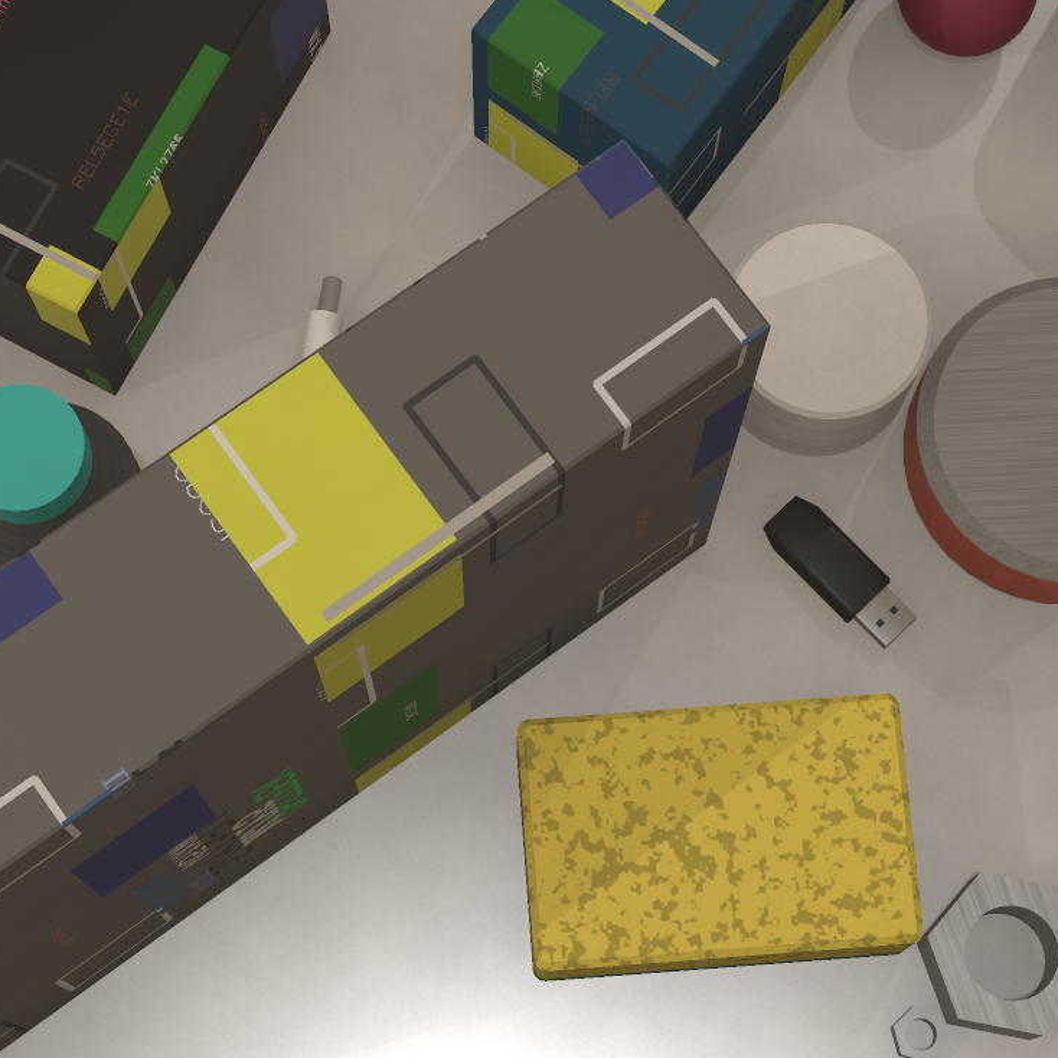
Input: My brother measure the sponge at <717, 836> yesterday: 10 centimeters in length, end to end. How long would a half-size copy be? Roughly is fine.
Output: 5 centimeters
